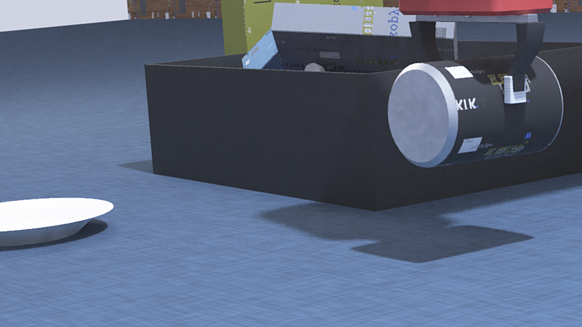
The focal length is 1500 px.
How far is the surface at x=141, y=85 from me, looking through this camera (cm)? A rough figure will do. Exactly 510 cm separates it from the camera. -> 510 cm
